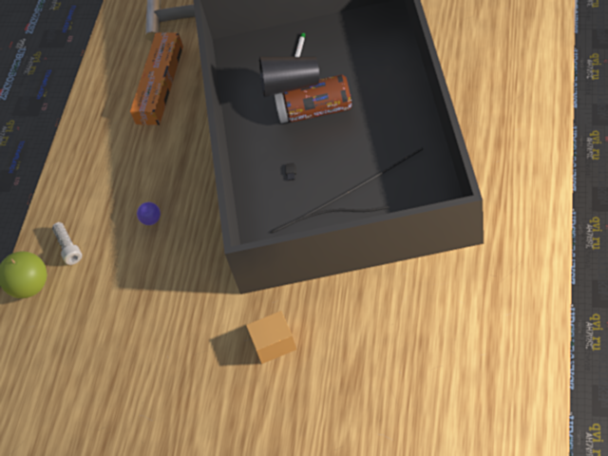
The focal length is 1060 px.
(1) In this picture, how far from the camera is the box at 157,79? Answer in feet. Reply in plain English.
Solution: Close to 6.5 feet.
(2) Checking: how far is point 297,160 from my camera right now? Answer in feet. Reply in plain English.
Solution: 6.1 feet or so.
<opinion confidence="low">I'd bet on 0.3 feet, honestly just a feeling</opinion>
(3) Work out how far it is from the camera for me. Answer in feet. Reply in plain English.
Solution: About 6.1 feet from the camera.
